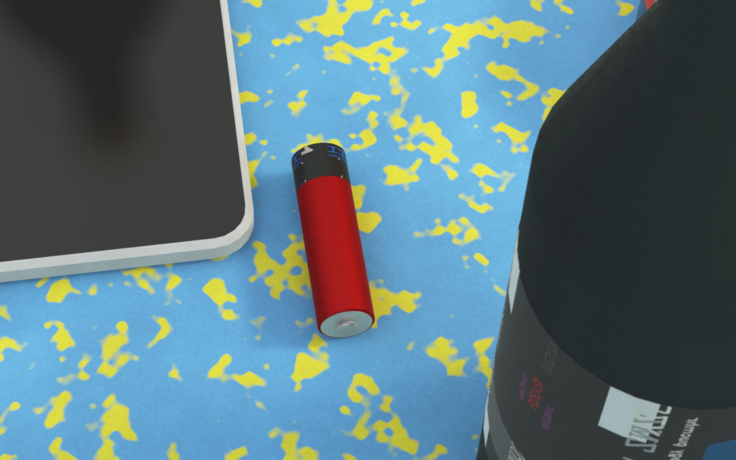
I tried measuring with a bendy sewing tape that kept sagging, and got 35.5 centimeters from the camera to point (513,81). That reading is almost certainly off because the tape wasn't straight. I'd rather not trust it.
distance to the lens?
46.2 centimeters
